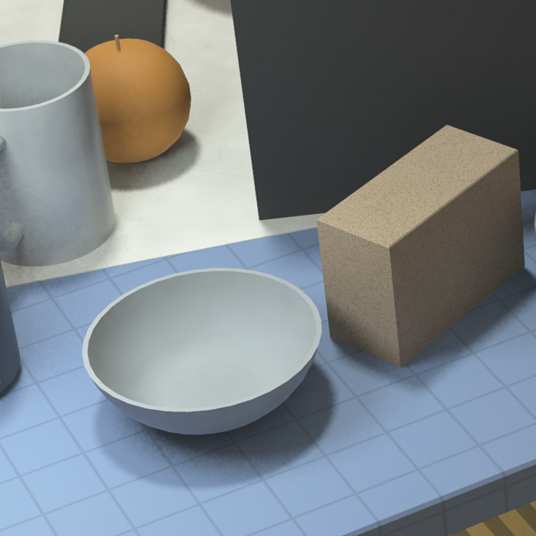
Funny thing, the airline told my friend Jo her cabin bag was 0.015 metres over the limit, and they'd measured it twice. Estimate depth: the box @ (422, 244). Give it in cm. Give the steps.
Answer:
Real size ≈ 14.5 cm
Edge pixels: (328, 318), (518, 163)
Apparent size = sqrt((518 - 328)^2 + (318 - 163)^2) = 245 px
Focal length ≈ 2450 px
Depth = focal length * real size / apparent size = 2450 * 14.5 / 245 = 145.0 cm
